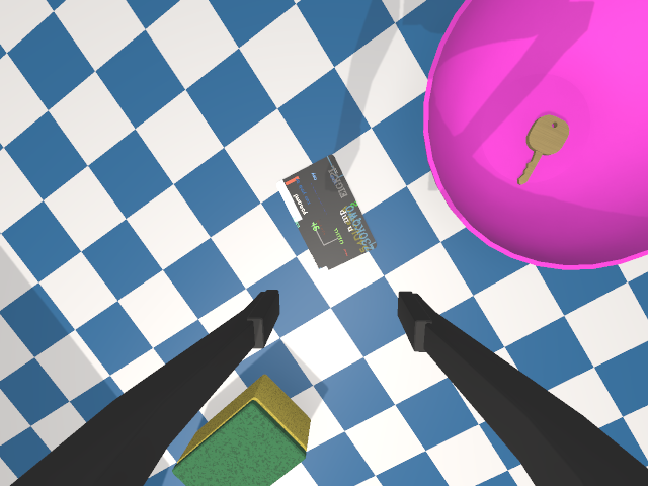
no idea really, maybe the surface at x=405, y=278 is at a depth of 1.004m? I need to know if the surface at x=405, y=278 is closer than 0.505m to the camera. yes
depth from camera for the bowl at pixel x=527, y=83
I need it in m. 0.207
